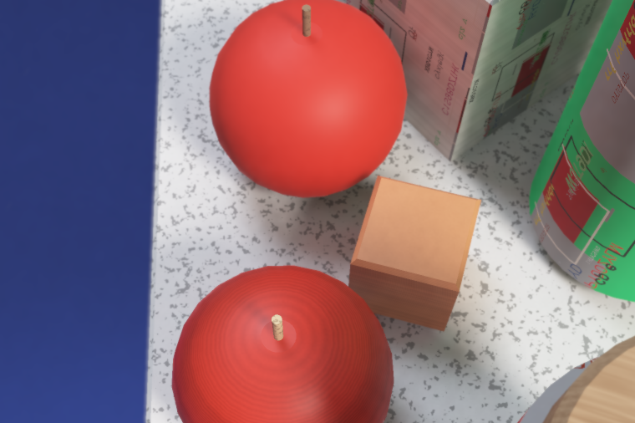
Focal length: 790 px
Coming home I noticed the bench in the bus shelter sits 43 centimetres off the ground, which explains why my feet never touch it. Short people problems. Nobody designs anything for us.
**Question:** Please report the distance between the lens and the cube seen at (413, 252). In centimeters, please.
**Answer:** 23.4

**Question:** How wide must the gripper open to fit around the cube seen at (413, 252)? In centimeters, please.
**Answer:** 3.2

